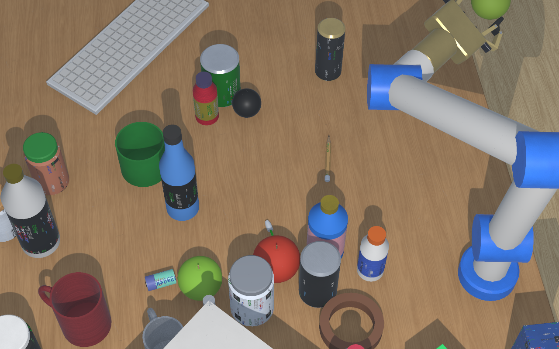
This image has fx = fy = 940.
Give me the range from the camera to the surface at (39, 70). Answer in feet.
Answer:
6.2
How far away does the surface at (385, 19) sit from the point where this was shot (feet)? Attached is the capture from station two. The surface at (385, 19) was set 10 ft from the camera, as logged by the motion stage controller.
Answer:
10
